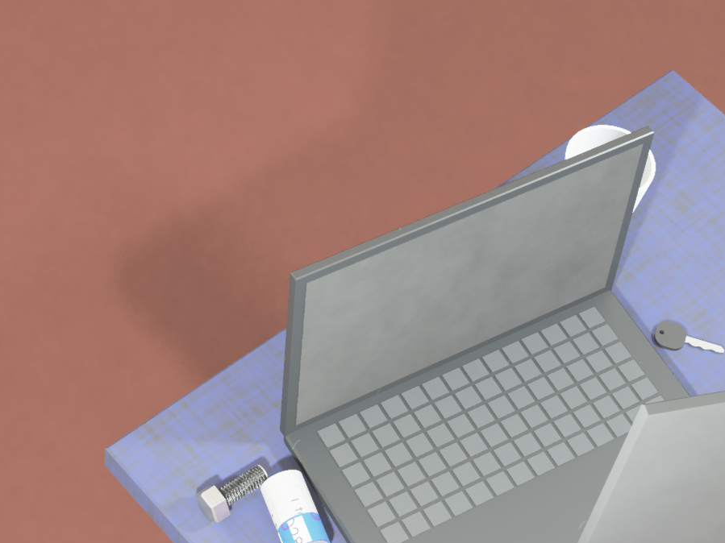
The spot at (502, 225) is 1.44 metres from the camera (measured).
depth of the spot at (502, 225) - 1.44 metres
